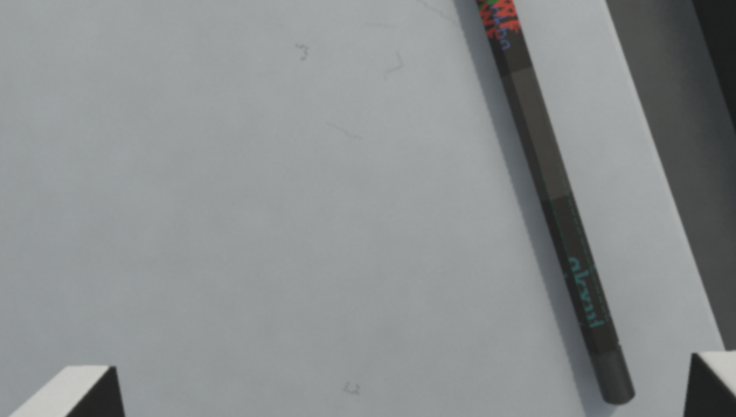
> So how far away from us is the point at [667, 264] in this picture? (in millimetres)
132 millimeters.
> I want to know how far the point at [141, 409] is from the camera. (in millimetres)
154 millimeters.
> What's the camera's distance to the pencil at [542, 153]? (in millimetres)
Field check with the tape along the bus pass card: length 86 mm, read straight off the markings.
124 millimeters.
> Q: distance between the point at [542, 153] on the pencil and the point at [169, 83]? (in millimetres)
92 millimeters.
